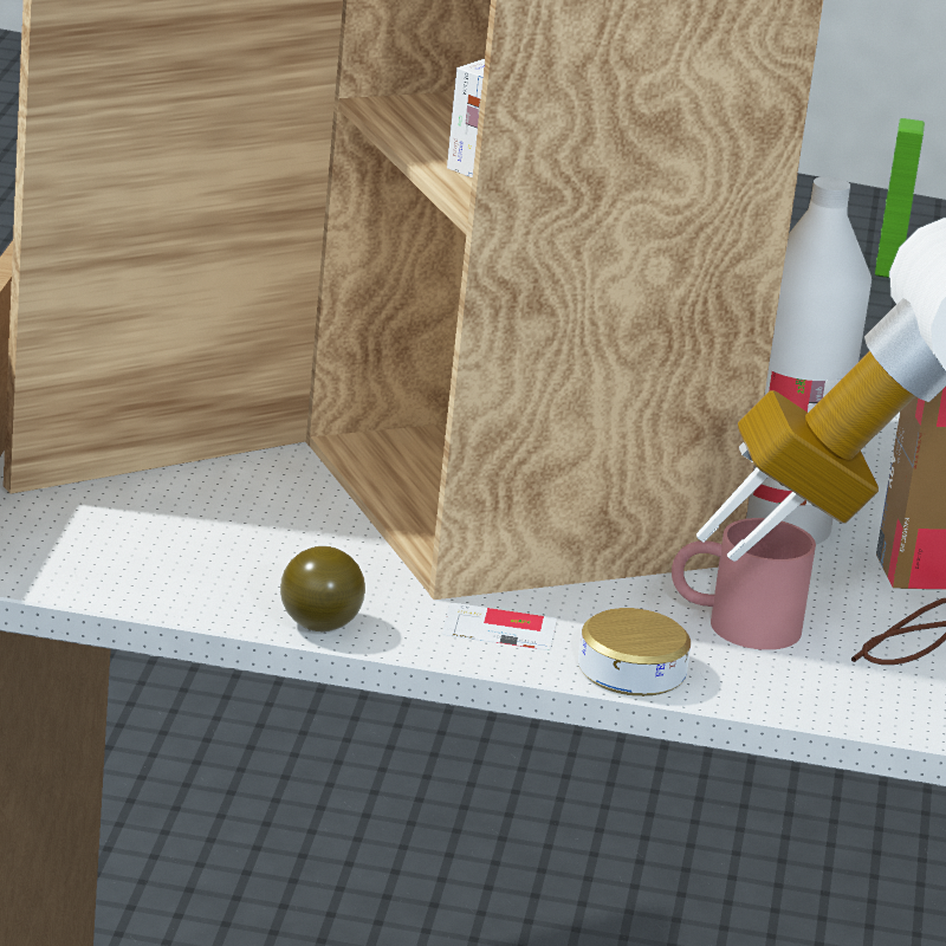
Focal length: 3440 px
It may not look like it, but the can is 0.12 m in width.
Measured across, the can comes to 0.12 m.
